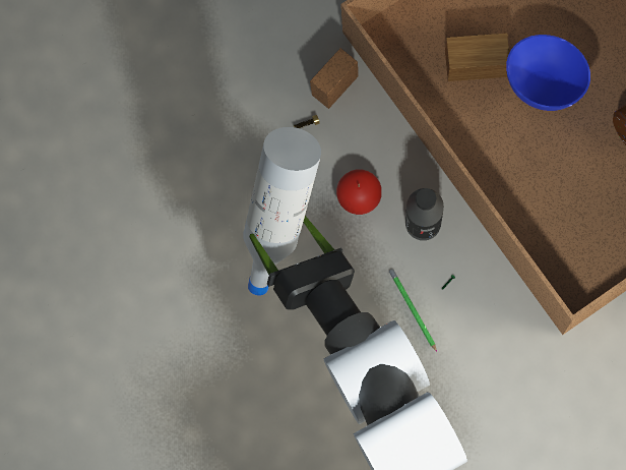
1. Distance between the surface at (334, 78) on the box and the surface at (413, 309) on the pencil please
0.38 metres.
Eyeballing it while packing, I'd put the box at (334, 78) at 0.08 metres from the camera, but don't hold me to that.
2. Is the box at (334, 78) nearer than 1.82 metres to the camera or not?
No.
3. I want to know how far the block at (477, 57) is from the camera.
2.34 metres.
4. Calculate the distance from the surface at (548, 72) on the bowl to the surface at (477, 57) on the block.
0.12 metres.
